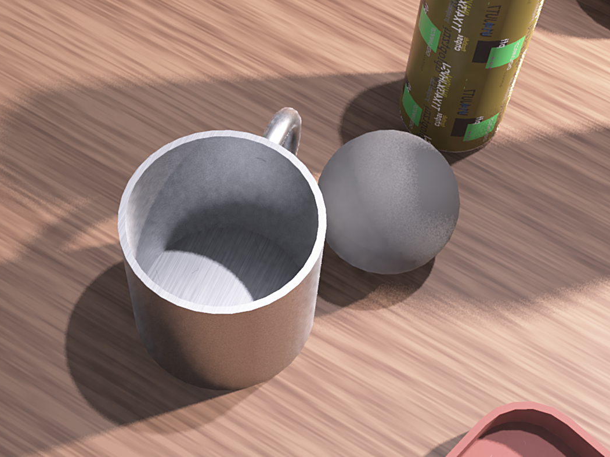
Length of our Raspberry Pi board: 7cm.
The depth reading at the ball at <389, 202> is 53cm.
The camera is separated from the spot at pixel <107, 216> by 59cm.
